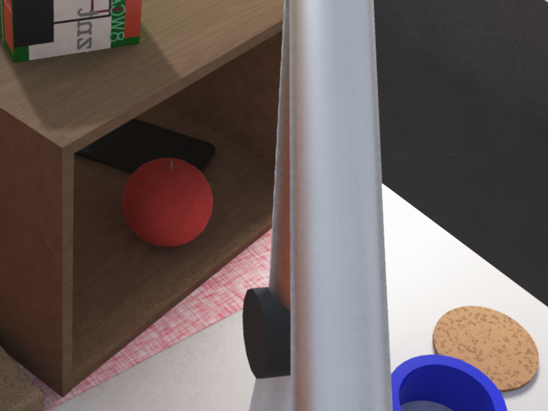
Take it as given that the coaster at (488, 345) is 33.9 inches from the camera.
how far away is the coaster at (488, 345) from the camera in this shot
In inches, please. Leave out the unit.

33.9

